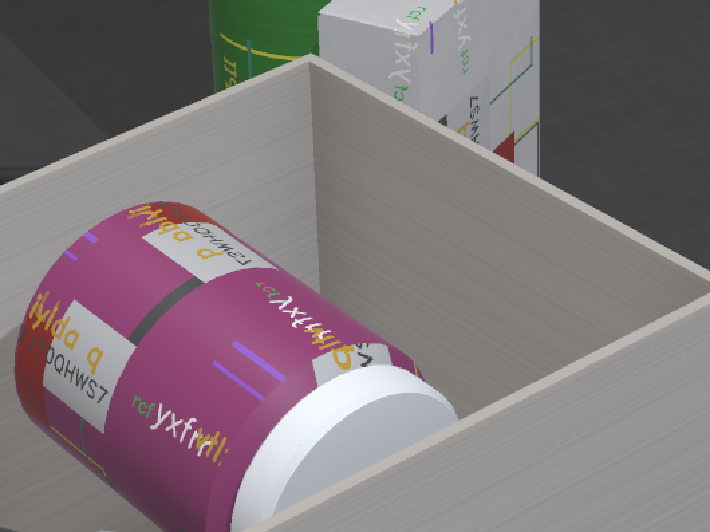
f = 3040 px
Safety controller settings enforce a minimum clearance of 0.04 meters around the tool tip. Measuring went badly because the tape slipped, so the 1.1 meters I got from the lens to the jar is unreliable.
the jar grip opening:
0.08 meters.
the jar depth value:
0.87 meters.
